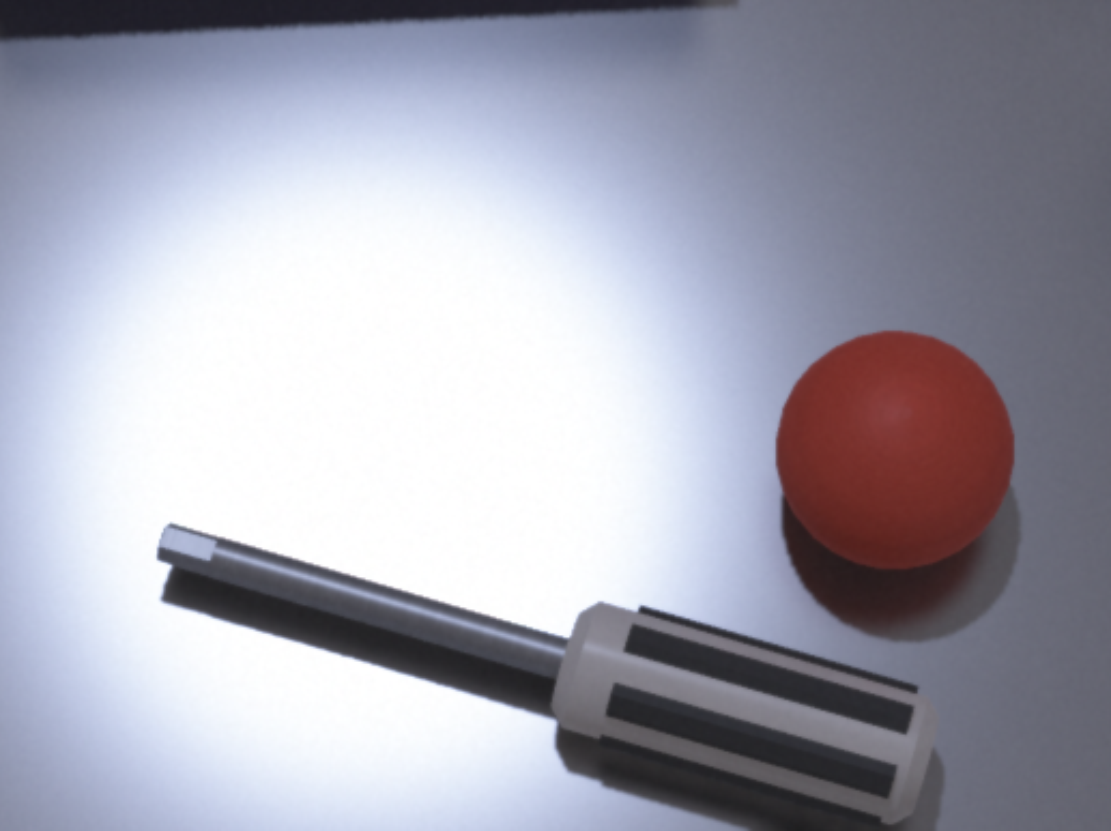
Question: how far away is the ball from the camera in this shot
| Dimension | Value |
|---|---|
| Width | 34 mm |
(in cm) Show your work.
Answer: Real size = 3.4 cm (from the question)
Edge pixels: (776, 449), (1013, 449)
Size in the image = 1013 − 776 = 237 px
Focal length ≈ 4320 px
Distance = focal length × real size / size in the image = 4320 × 3.4 / 237 = 62.0 cm
